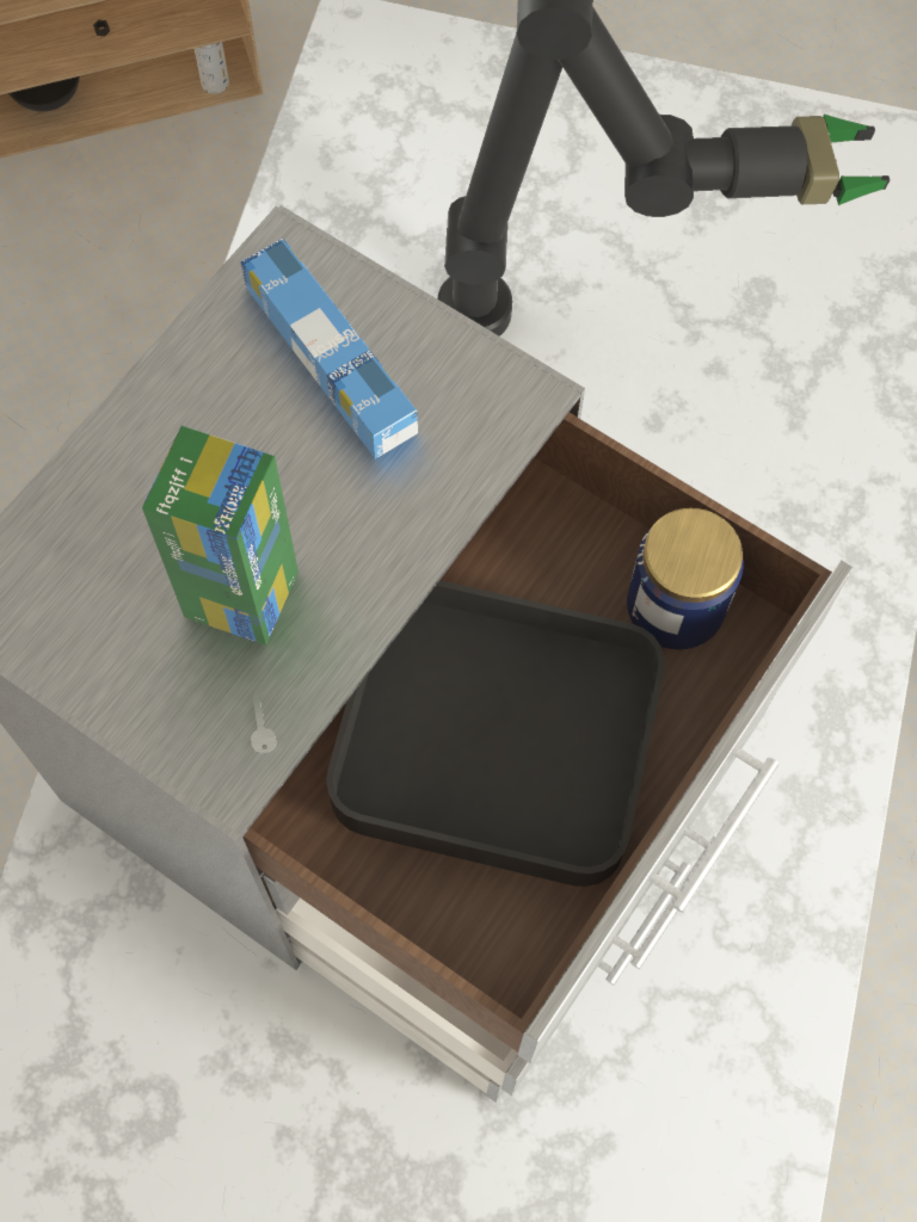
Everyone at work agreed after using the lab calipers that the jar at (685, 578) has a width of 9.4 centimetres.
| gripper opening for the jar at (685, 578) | 9.4 centimetres. |
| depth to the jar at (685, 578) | 151.6 centimetres. |
